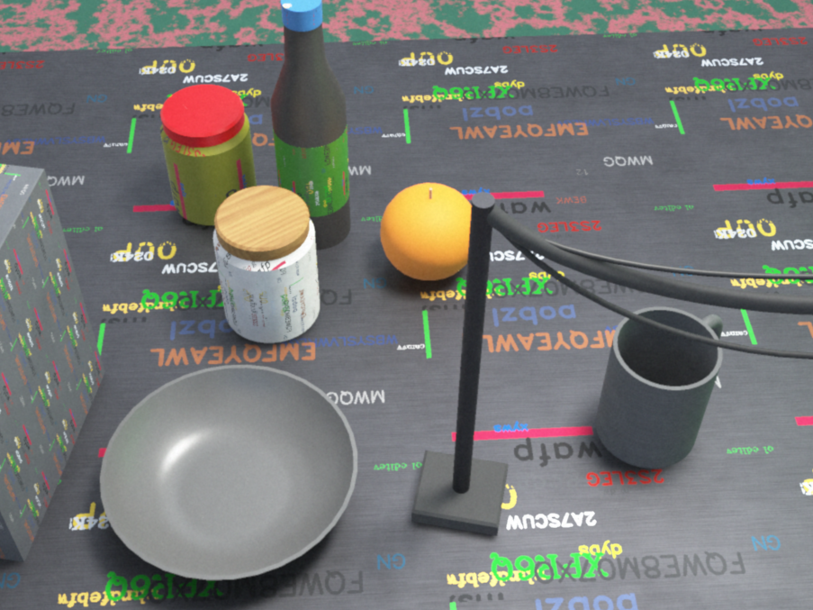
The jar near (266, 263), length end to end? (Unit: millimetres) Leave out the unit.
124
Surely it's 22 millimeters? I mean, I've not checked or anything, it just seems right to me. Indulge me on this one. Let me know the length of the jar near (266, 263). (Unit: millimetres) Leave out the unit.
124
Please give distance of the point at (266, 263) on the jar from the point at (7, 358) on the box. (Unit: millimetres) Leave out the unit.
208
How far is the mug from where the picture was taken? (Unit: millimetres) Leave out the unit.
799
